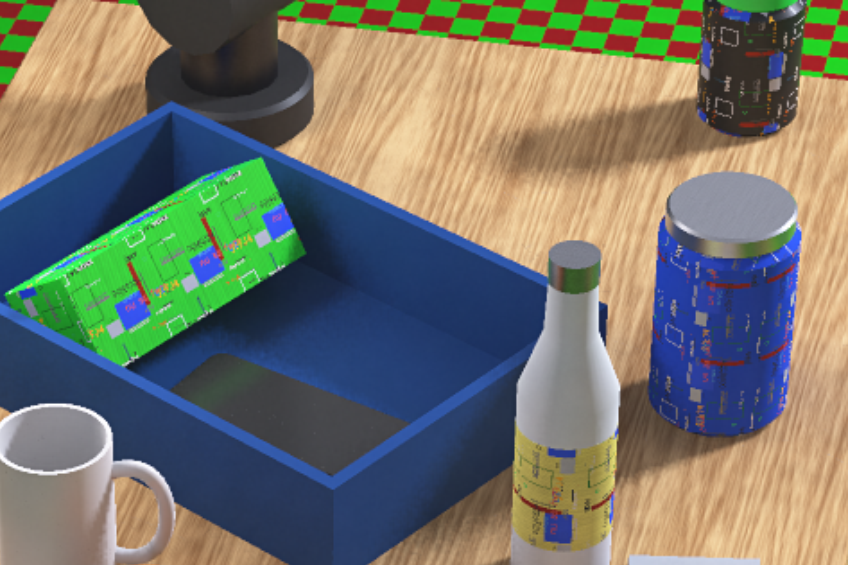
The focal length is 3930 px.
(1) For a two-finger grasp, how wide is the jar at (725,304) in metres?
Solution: 0.08m
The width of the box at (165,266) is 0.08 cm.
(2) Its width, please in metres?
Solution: 0.08 cm can't be right. It looks like about 0.08m.
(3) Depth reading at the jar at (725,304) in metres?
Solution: 2.42m
